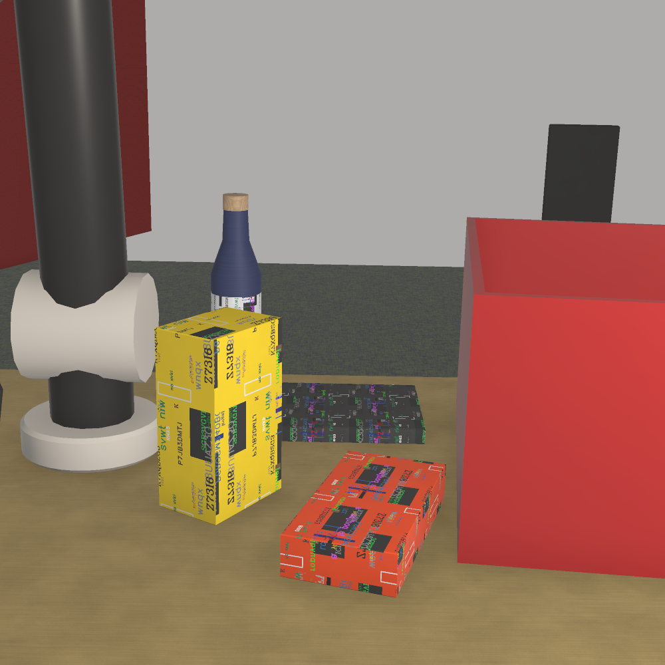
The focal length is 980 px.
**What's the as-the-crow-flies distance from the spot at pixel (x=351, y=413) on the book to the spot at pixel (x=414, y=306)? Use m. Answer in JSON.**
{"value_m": 3.629}

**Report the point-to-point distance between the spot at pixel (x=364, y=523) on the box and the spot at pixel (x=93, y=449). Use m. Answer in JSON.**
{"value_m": 0.302}

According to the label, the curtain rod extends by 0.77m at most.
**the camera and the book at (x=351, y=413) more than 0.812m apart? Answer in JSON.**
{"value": true}

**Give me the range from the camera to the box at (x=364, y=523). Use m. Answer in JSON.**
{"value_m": 0.765}

